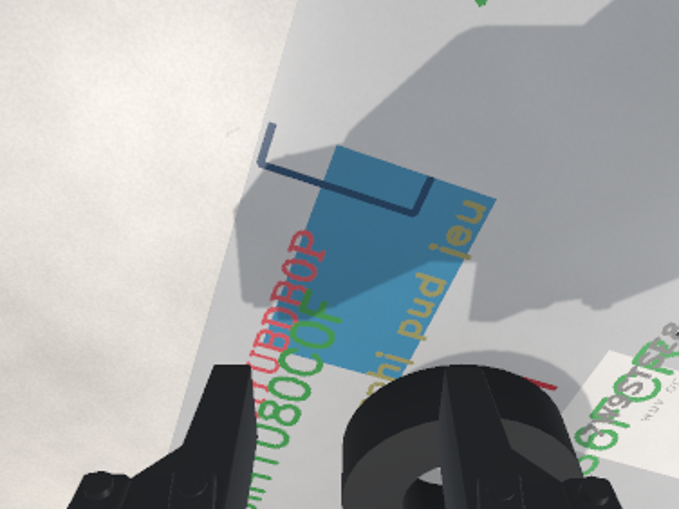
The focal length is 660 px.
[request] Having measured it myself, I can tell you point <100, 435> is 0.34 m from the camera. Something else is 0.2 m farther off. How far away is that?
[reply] 0.54 m.
